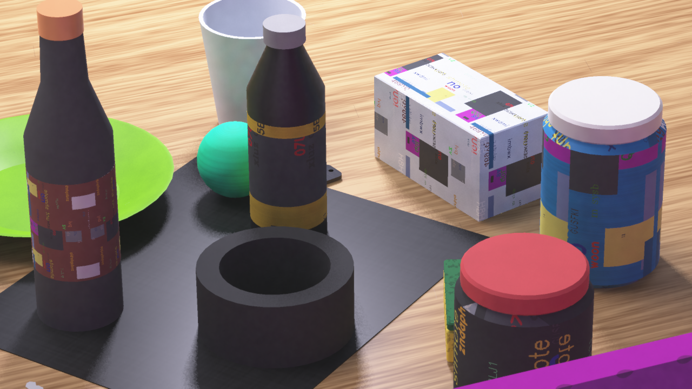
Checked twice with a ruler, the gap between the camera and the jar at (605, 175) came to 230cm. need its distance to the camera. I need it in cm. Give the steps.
Depth = 230.0 cm (given)
So the depth is 230.0 cm.
